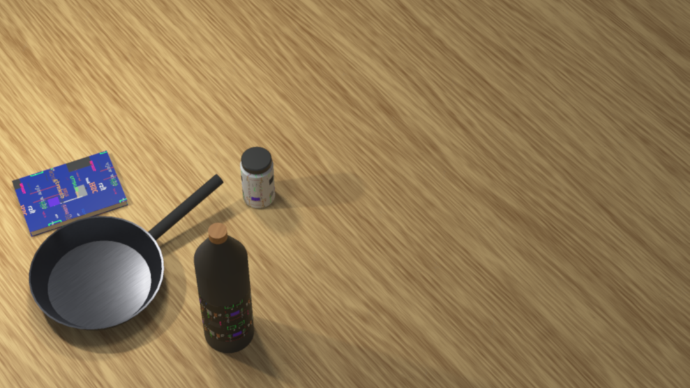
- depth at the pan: 8.2 ft.
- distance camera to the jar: 8.2 ft.
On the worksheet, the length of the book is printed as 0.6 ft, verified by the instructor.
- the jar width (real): 0.2 ft.
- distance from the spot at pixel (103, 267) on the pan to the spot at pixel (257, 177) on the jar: 1 ft.
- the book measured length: 0.6 ft.
